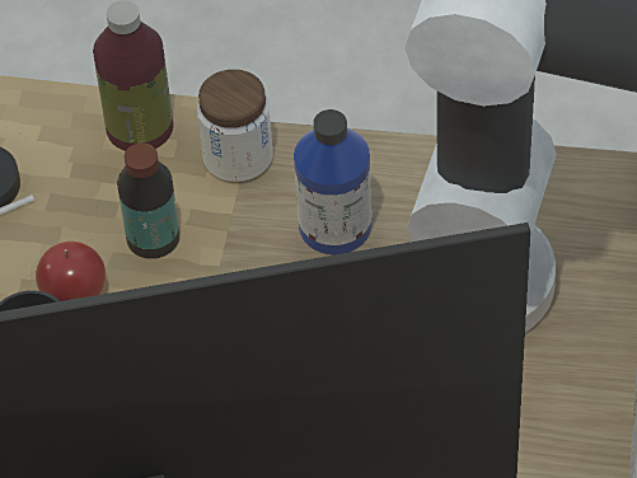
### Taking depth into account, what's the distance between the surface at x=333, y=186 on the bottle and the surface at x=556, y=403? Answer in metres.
Straight line: 0.28m.

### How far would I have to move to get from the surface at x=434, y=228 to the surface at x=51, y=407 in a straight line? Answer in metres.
Roughly 0.49m.

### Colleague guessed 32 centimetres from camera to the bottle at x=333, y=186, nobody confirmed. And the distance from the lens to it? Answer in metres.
The bottle at x=333, y=186 sits about 2.15m away.

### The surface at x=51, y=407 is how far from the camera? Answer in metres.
Its depth is about 1.68m.

